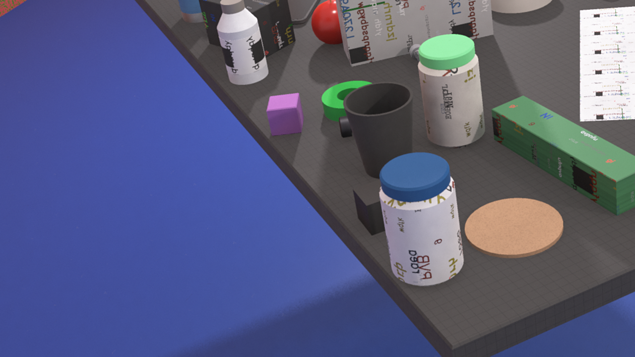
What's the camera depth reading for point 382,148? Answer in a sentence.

It's 1081 mm away.

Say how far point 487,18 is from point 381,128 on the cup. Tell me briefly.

Roughly 362 mm in a straight line.

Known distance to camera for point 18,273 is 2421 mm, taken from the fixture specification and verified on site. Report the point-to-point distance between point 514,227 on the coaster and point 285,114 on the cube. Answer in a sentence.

It comes to 361 mm.

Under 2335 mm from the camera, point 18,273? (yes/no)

No

